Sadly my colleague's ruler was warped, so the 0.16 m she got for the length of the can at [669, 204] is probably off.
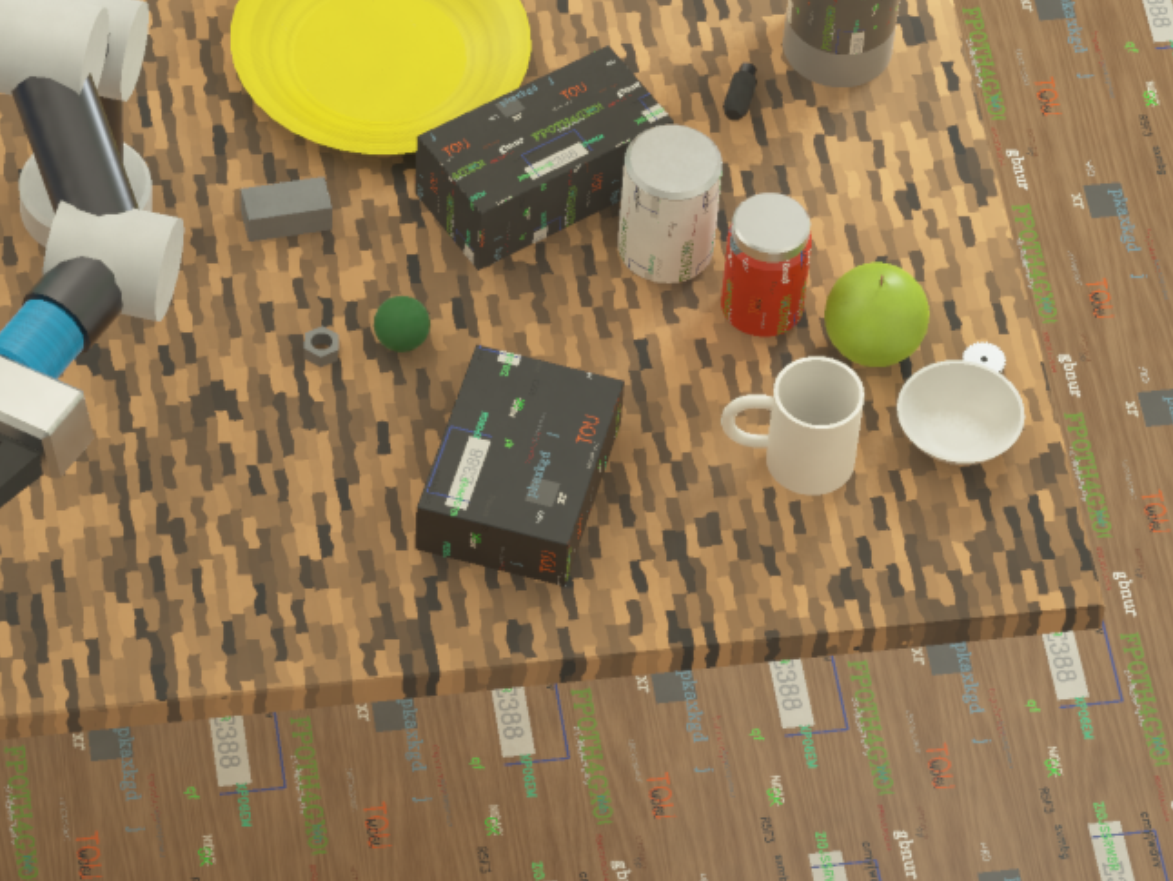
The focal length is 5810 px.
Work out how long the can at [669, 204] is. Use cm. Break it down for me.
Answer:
Depth ≈ 442.8 cm
Opposite edges: (661, 282), (677, 125)
Size in the image = √((677 - 661)² + (282 - 125)²) = 158 px
Real size = depth · size in the image / focal length = 442.8 · 158 / 5810 = 12.0 cm
